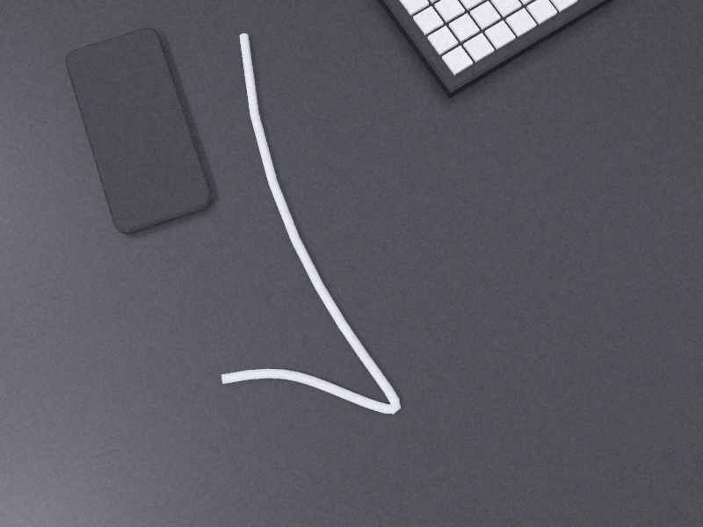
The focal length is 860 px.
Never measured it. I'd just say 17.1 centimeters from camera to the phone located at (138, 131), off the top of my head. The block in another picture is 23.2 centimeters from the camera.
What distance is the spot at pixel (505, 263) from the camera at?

60.9 centimeters

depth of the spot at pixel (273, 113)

63.4 centimeters

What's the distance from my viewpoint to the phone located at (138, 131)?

62.1 centimeters

